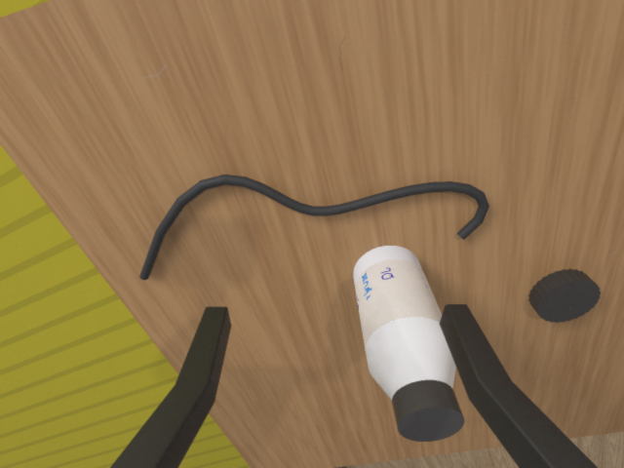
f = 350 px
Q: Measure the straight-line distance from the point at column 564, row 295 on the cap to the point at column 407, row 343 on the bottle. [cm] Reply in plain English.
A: Roughly 15.1 centimetres in a straight line.
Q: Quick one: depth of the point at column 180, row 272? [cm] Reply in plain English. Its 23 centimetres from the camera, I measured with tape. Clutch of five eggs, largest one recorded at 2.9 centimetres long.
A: That's 23 centimetres.
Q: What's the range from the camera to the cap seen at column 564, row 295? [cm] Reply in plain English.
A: The depth is 22.9 centimetres.
